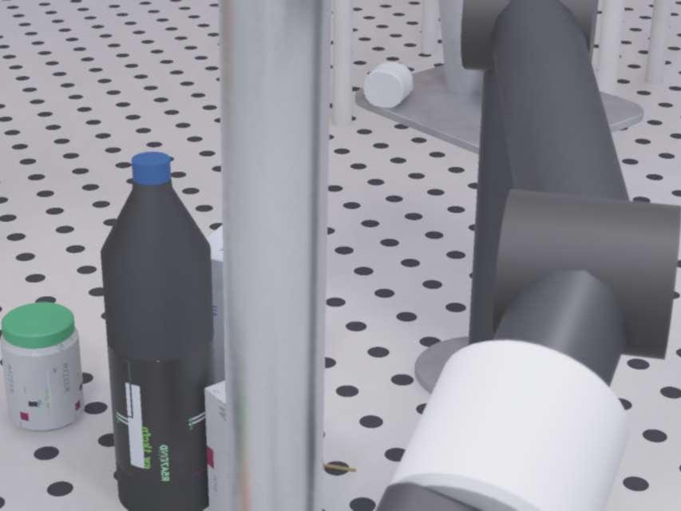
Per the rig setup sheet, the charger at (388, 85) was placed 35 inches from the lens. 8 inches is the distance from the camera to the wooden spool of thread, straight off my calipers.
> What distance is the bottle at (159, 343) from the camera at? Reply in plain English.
The camera is 31 inches from the bottle at (159, 343).
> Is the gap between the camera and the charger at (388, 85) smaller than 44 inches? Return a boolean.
True
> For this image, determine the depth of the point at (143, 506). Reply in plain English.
The depth is 33 inches.
